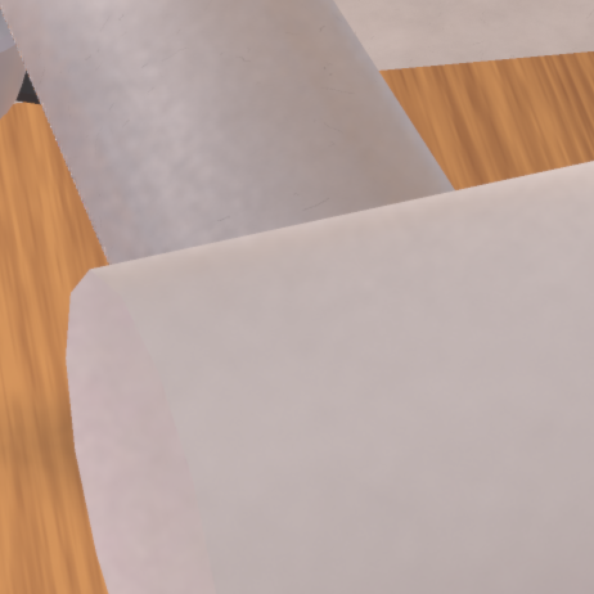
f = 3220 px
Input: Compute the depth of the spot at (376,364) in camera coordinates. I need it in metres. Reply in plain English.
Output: The spot at (376,364) has a depth from the camera of 0.599 meters.
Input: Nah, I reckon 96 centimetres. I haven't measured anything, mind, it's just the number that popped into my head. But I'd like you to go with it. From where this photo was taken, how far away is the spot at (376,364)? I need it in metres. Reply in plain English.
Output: The depth of the spot at (376,364) is 0.599 meters.
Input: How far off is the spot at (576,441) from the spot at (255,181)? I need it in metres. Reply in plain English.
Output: A string stretched from the spot at (255,181) to the spot at (576,441) would measure 0.106 meters.
